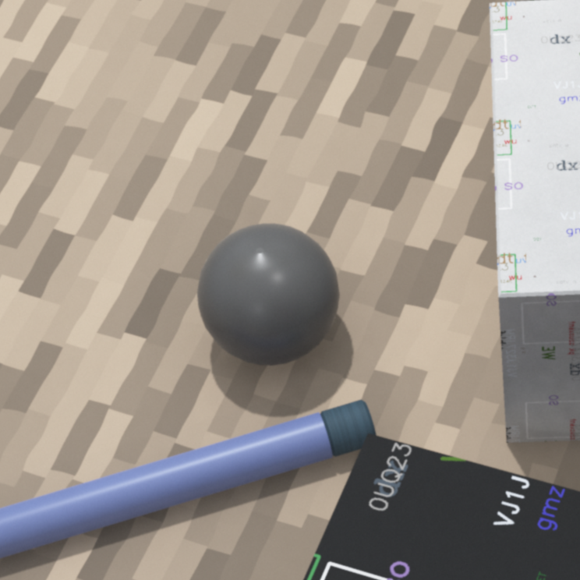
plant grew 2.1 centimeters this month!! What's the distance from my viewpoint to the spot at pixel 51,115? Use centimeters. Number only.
78
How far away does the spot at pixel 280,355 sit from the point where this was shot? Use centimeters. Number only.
68.1
